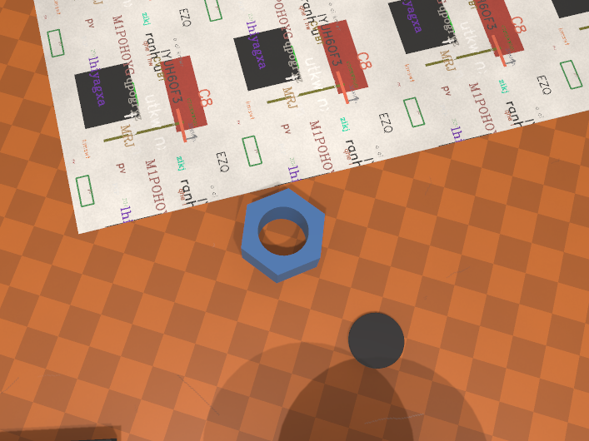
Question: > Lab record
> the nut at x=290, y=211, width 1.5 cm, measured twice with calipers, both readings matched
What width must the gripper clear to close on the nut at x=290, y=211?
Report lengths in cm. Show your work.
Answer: Real span = 1.5 cm (from the question)
There's nothing to calculate: the width is 1.5 cm.
